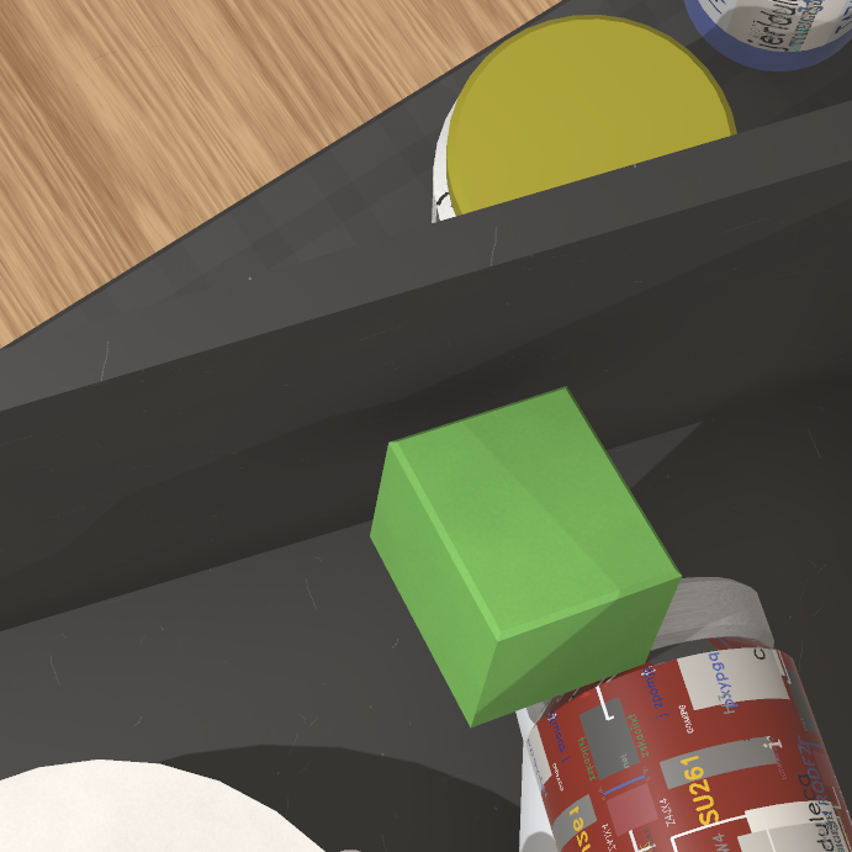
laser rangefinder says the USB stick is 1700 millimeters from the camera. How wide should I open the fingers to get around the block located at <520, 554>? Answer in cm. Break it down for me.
Distance from the camera ≈ 47.0 cm
Edge pixels: (408, 609), (631, 492)
Span in pixels = sqrt((631 - 408)^2 + (609 - 492)^2) = 252 px
Focal length ≈ 2180 px
Real span = distance from the camera * span in pixels / focal length = 47.0 * 252 / 2180 = 5.4 cm
